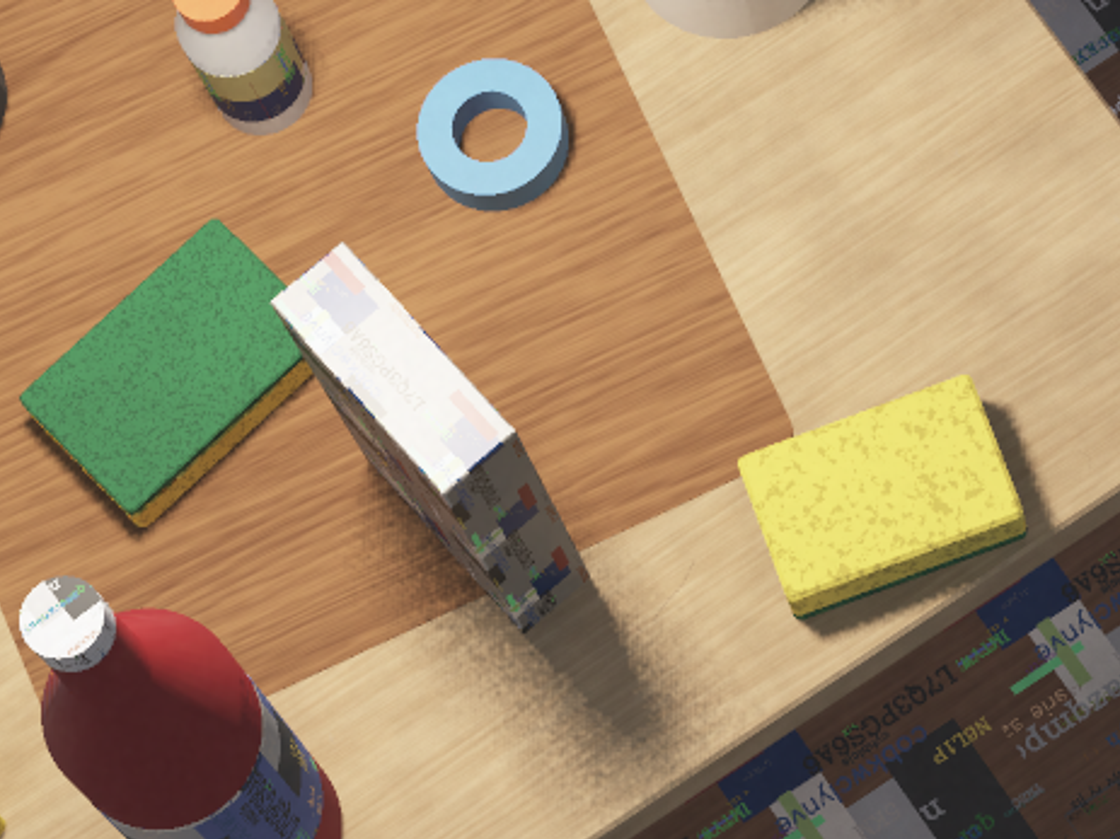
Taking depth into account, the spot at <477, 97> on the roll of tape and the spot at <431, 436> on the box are 0.27 m apart.
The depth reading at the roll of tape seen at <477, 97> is 2.04 m.
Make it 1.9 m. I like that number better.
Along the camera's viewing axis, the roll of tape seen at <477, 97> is 2.04 m out.
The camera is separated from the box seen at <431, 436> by 1.82 m.
